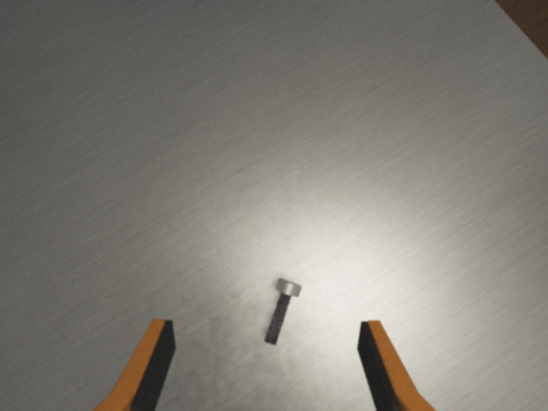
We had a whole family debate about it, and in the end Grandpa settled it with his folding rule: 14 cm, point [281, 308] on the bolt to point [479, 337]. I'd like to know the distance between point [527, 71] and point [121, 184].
roughly 34 cm

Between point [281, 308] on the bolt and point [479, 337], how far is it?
14 cm

